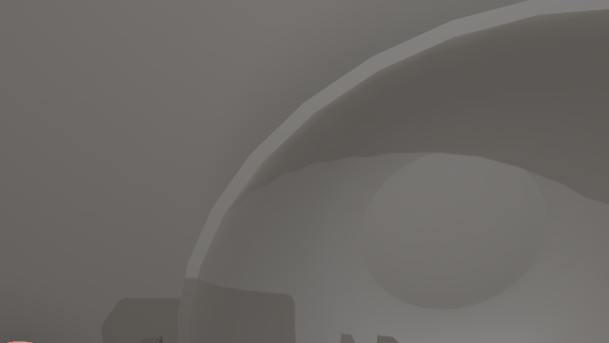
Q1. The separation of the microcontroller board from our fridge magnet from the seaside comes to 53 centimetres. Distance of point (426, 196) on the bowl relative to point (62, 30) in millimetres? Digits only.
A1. 143

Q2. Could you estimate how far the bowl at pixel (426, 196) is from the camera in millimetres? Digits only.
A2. 168

